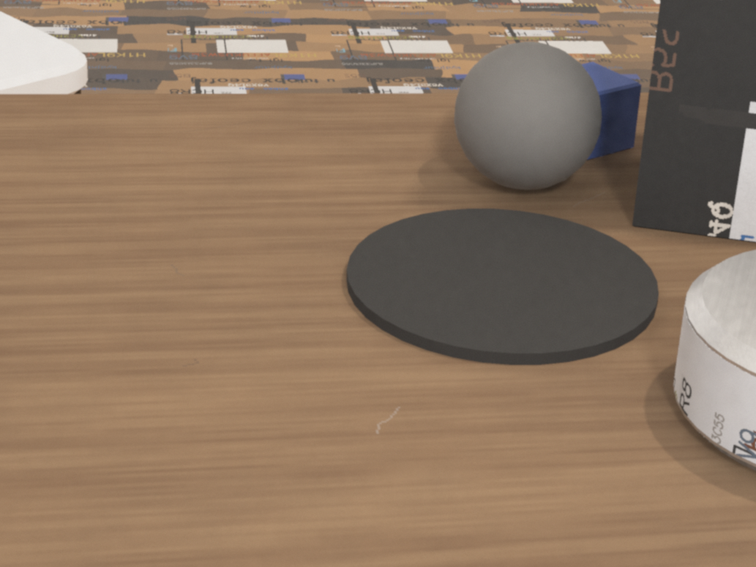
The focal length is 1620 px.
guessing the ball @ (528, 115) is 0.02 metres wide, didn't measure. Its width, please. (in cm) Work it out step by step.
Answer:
Depth: about 57.1 cm
Edge pixels: (454, 115), (601, 115)
Size in the image = 601 - 454 = 147 px
True size = depth * size in the image / focal length = 57.1 * 147 / 1620 = 5.2 cm
